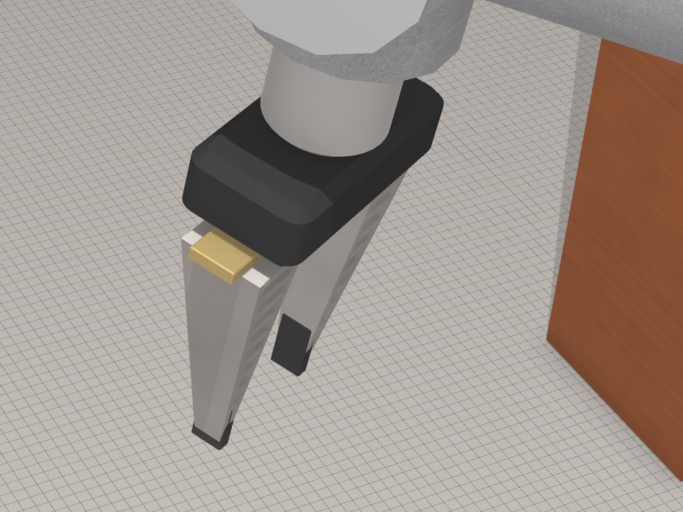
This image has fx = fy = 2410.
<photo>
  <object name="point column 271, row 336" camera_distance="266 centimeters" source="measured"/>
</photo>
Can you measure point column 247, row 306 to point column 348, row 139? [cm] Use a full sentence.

Taking depth into account, point column 247, row 306 and point column 348, row 139 are 7.3 cm apart.

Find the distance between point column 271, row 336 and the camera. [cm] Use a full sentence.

Seen from the camera, point column 271, row 336 lies at a depth of 266 cm.

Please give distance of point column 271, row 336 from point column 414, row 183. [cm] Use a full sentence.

Point column 271, row 336 and point column 414, row 183 are 34.9 cm apart.

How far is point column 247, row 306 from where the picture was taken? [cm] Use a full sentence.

Relative to the camera, point column 247, row 306 sits at a depth of 87.1 cm.

